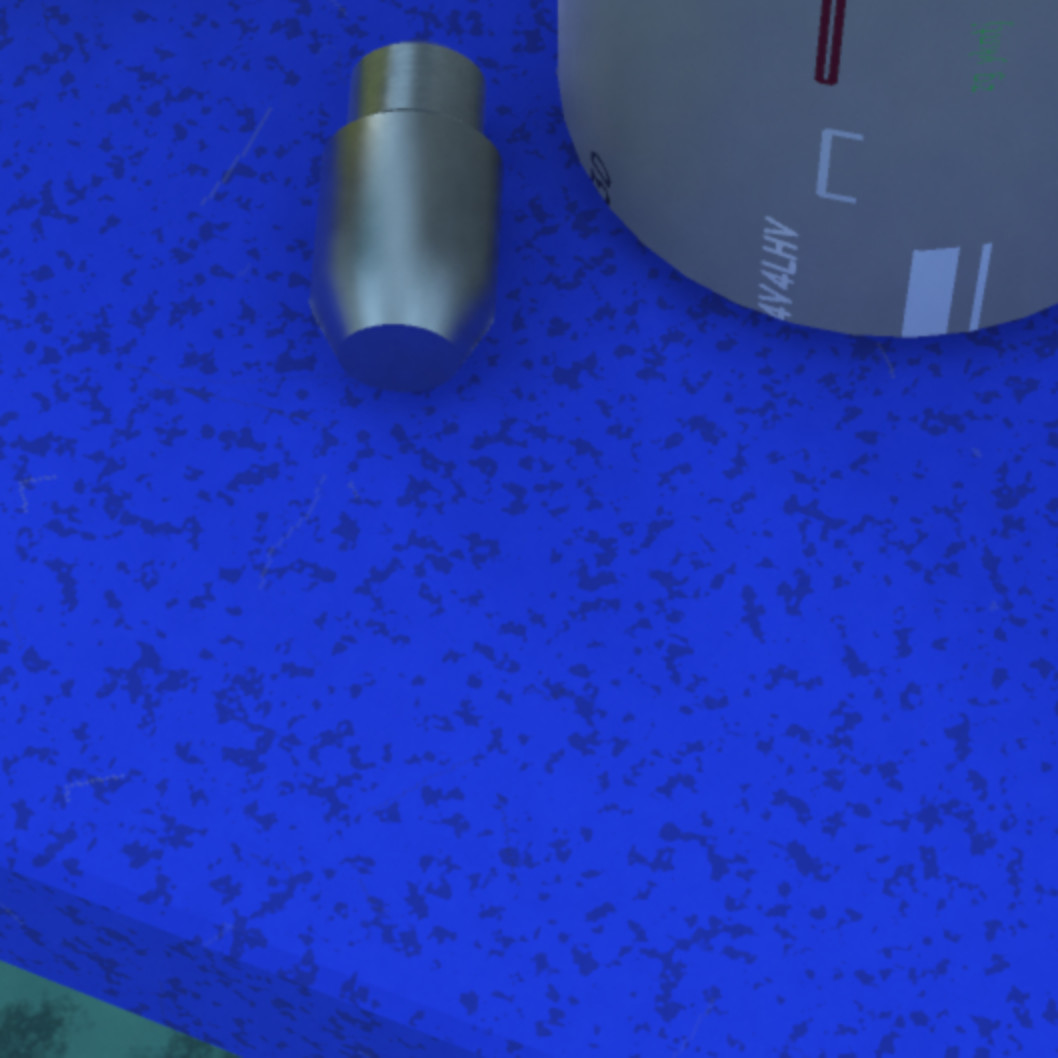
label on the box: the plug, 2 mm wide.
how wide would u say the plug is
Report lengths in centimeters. About 2 cm, going by the photo. Is 2 mm a typo?
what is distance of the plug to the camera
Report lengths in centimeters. 42.2 cm.
